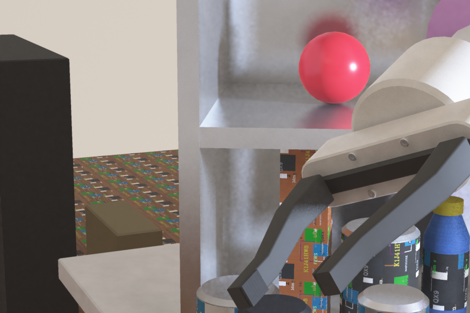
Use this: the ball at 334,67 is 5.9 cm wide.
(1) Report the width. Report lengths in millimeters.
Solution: 59 mm wide.
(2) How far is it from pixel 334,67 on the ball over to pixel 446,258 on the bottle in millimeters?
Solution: I get 209 mm.
